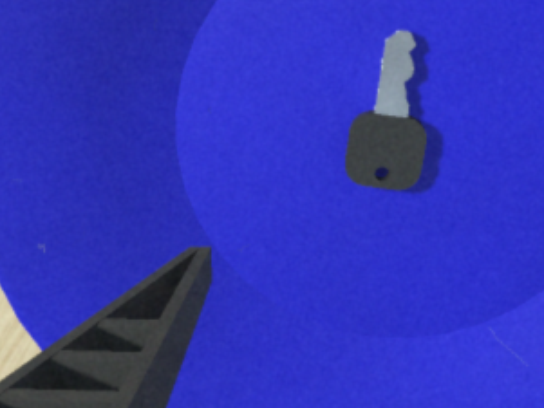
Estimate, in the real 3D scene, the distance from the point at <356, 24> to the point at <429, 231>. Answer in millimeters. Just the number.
60
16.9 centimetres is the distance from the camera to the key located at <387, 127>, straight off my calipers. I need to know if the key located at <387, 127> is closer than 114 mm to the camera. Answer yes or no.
no
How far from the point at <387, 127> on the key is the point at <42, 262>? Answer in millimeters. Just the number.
89
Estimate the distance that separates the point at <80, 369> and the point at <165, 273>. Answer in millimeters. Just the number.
24
